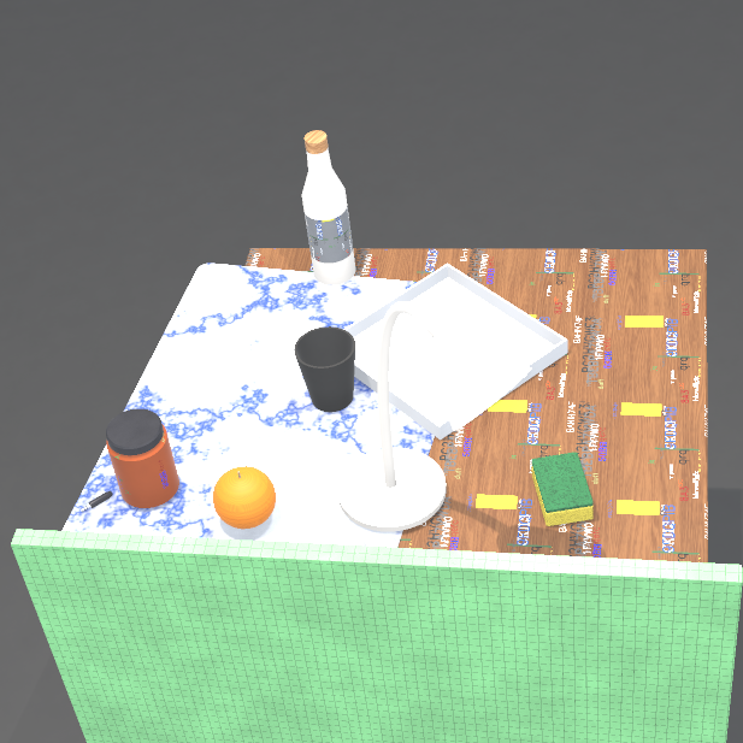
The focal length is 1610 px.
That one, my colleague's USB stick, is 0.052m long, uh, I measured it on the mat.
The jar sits 1.95m from the camera.
